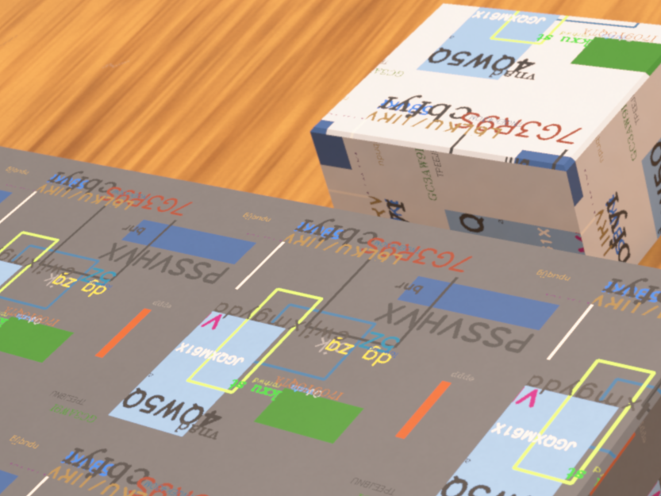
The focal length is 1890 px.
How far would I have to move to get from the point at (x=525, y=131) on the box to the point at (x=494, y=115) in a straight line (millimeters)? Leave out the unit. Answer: 10
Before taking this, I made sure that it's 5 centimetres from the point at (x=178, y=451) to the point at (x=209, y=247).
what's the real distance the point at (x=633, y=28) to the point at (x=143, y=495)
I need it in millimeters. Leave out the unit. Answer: 169
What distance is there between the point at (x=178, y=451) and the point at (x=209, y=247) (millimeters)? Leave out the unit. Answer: 50
